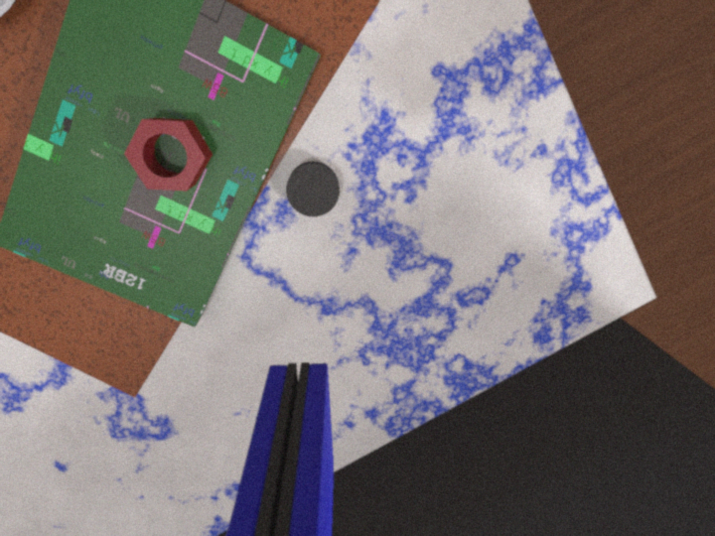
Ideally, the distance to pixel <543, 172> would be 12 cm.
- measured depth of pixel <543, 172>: 33.4 cm
